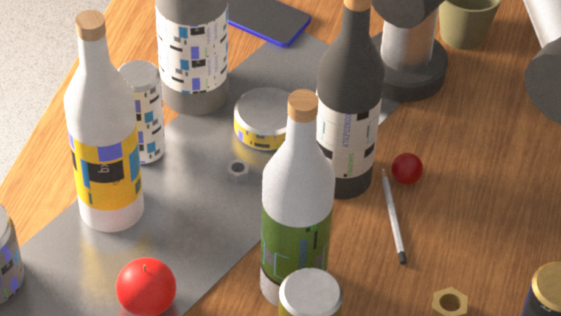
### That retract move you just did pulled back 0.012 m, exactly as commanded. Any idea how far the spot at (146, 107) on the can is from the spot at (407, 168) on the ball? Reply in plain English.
I'd say 0.32 m.

